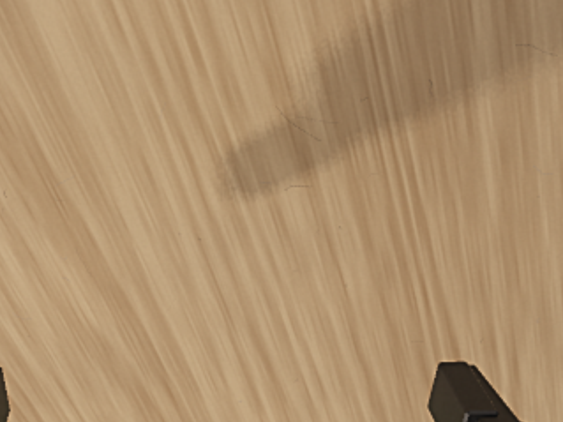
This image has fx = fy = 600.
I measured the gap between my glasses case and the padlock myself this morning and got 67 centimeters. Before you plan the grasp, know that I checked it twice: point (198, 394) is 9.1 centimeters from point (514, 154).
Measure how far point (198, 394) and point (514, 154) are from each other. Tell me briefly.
9.1 centimeters
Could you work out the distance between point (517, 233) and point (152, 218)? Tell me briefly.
I get 7.8 centimeters.
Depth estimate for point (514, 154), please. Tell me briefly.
The camera is 12.9 centimeters from point (514, 154).
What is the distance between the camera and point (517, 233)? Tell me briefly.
The camera is 13.9 centimeters from point (517, 233).
